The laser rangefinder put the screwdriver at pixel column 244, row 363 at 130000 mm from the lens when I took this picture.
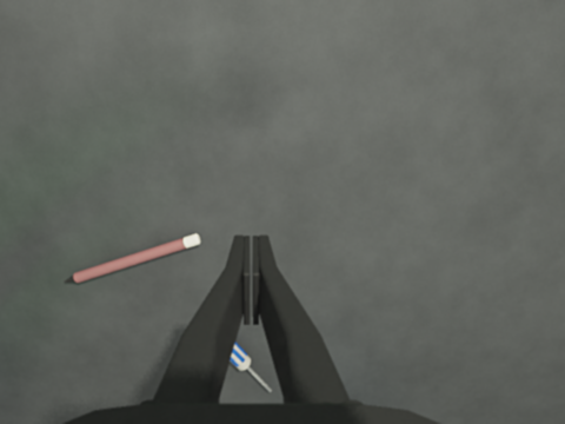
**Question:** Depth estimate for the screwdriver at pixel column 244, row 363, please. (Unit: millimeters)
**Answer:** Roughly 397 mm. The 130000 mm figure must have the wrong number or unit.

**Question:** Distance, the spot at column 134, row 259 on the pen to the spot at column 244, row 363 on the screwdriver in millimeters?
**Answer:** Somewhere around 147 mm.

